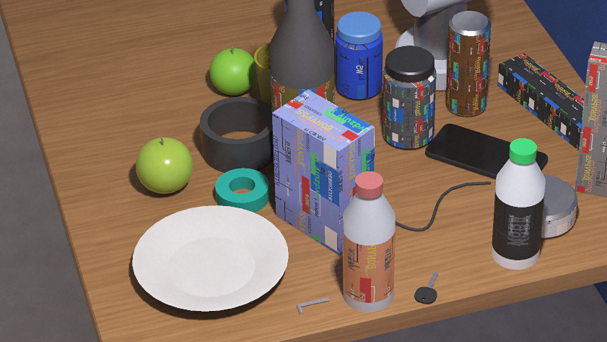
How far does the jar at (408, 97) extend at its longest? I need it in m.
I make the jar at (408, 97) about 0.13 m.
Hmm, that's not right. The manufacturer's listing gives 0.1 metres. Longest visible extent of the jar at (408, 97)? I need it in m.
0.1 m.
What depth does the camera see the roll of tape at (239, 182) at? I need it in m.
Depth: 1.62 m.
